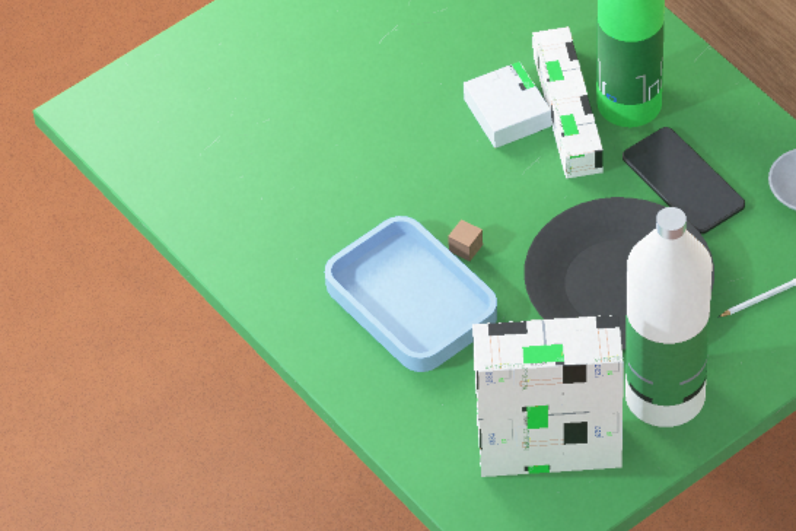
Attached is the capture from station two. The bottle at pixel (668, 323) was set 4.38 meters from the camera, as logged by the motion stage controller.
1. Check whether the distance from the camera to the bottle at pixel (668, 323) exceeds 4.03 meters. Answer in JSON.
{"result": true}
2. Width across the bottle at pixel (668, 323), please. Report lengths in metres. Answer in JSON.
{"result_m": 0.11}
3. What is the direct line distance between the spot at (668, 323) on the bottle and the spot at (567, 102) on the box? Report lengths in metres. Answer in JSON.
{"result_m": 0.61}
